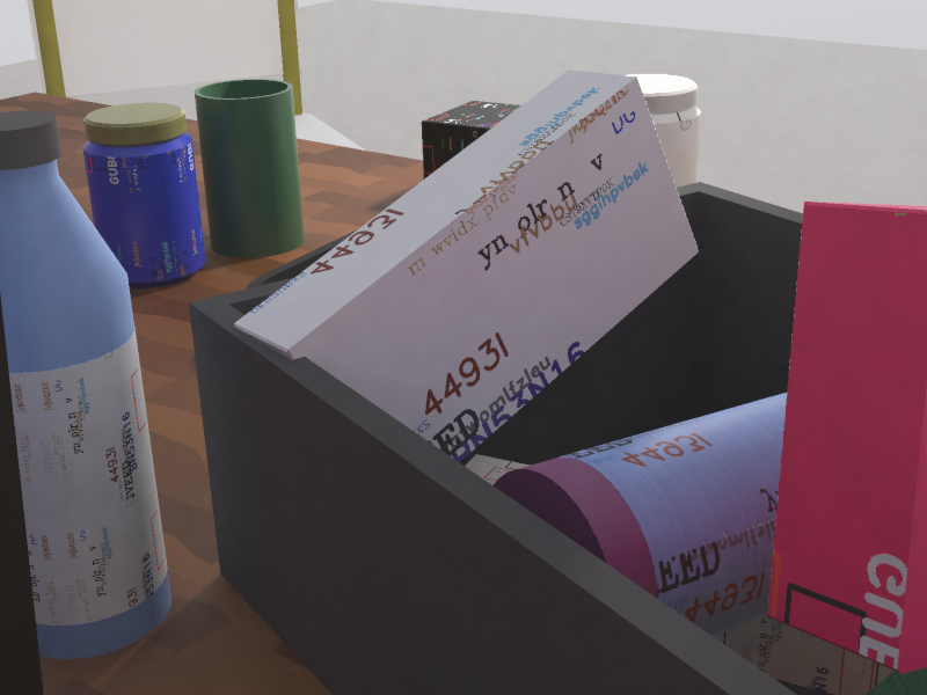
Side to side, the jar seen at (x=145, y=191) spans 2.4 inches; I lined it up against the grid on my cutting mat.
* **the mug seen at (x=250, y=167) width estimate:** 2.3 inches
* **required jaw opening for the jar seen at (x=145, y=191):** 2.4 inches
